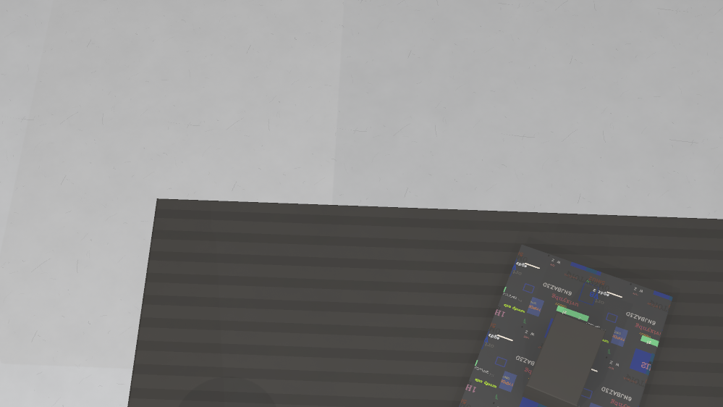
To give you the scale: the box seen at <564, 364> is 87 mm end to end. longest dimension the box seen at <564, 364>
87 mm.
